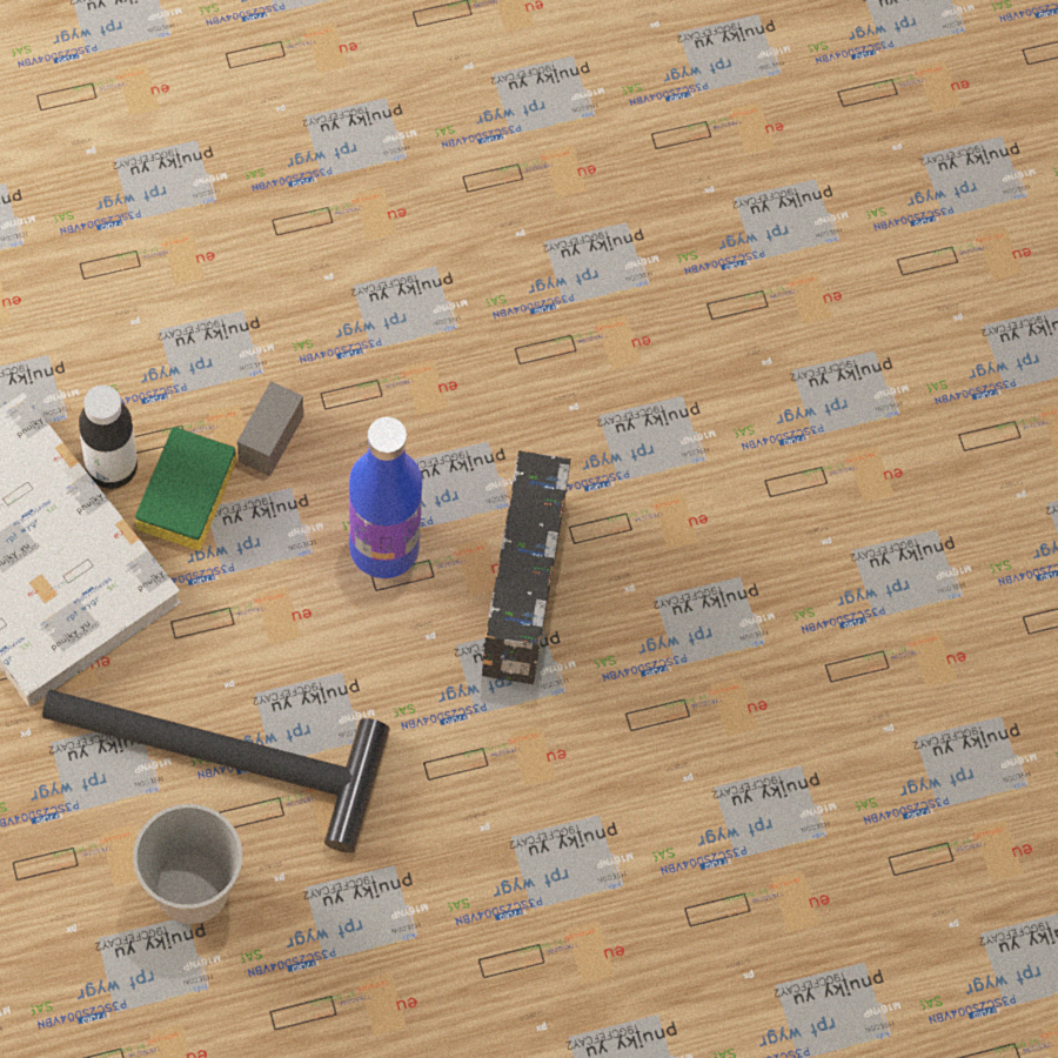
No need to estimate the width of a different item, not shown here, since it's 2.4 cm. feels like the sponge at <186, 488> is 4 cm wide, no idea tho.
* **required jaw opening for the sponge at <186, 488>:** 6 cm.
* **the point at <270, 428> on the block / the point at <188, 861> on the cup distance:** 38 cm.
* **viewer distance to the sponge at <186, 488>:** 309 cm.
